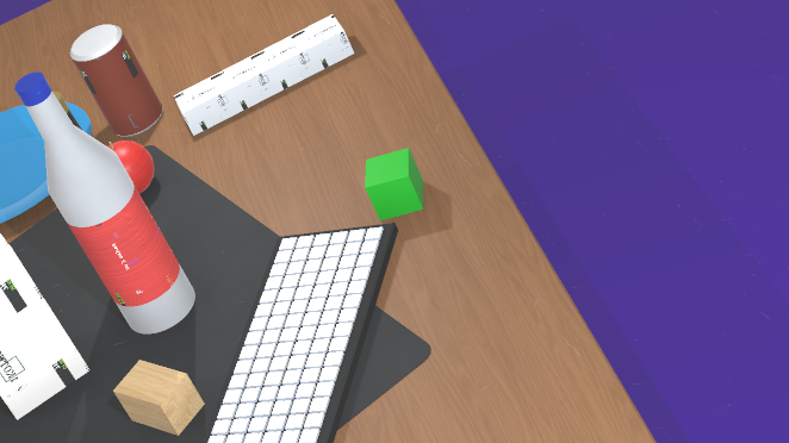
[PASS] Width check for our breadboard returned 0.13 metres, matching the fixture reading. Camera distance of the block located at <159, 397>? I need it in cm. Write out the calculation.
Physical span ≈ 7.7 cm
Edge pixels: (128, 371), (189, 422)
Span in pixels = √((189 - 128)² + (422 - 371)²) = 80 px
Focal length ≈ 1820 px
Depth = focal length × physical span / span in pixels = 1820 × 7.7 / 80 = 175.2 cm
